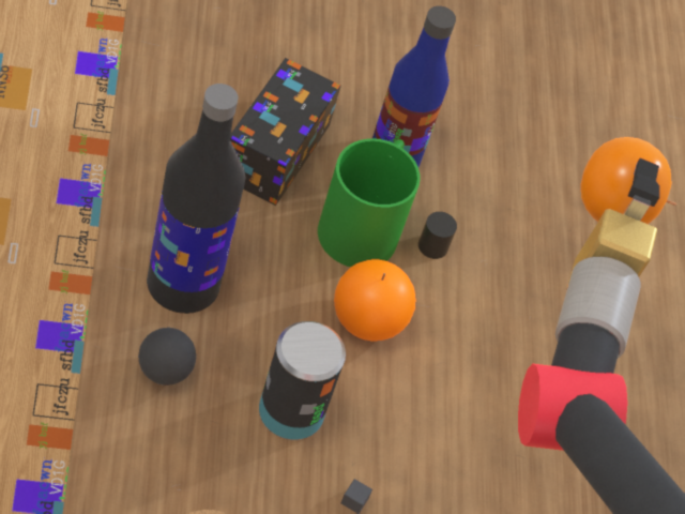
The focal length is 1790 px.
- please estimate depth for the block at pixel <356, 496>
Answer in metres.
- 1.72 metres
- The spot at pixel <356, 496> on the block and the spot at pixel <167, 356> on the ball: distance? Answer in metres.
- 0.23 metres
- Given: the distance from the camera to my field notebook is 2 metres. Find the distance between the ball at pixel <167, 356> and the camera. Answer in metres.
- 1.73 metres
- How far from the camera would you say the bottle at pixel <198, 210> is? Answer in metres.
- 1.68 metres
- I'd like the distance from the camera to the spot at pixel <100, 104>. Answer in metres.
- 3.08 metres
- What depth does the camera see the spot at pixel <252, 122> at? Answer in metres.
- 1.89 metres
